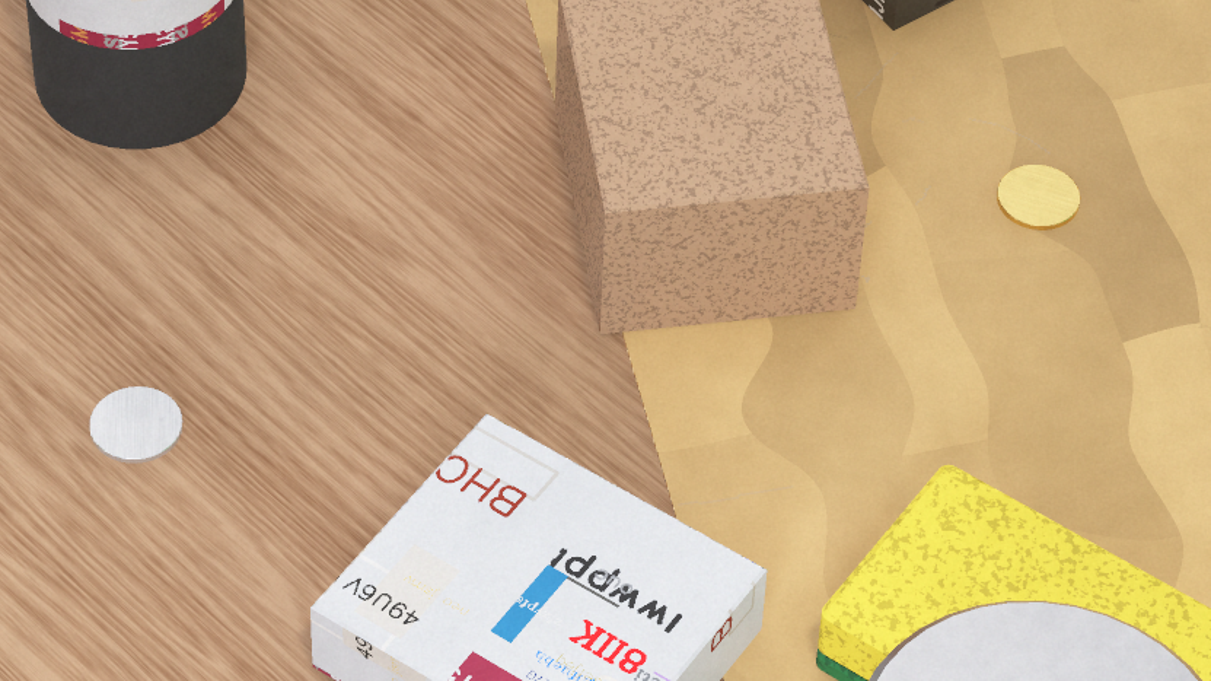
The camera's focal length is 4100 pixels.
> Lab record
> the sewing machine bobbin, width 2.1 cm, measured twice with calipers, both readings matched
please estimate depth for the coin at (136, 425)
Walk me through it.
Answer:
Real span ≈ 2.4 cm
Edge pixels: (89, 425), (182, 425)
Apparent span = 182 − 89 = 93 px
Depth = focal length × real span ÷ apparent span = 4100 × 2.4 ÷ 93 = 105.8 cm
